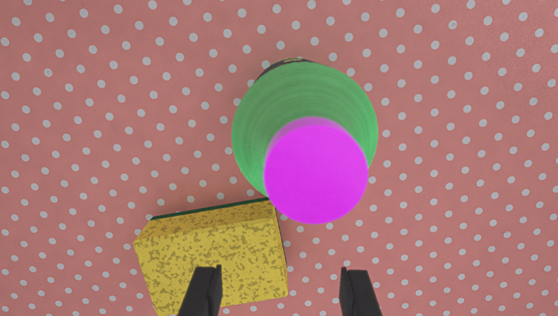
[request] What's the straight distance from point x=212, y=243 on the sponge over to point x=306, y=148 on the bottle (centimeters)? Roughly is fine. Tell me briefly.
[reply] It comes to 16 cm.
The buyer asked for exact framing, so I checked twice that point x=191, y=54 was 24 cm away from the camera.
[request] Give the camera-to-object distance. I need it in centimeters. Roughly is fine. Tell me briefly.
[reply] 24 cm, going by the figure you gave.
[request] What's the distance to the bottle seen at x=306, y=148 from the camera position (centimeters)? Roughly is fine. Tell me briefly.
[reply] The camera is 10 cm from the bottle seen at x=306, y=148.
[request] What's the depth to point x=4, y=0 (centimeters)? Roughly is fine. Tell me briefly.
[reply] Depth: 23 cm.
